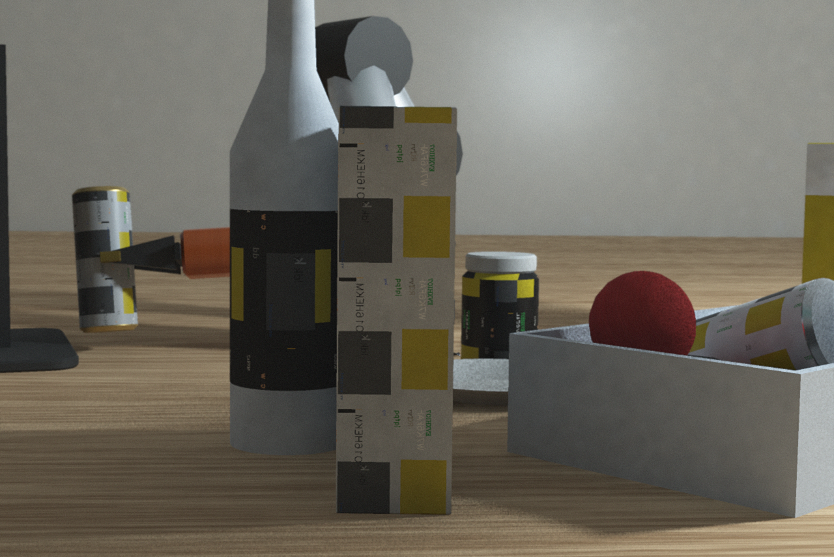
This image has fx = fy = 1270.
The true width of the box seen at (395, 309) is 5.9 cm.
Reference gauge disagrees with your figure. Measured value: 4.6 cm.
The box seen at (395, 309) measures 4.6 cm across.
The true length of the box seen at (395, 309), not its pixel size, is 16.1 cm.
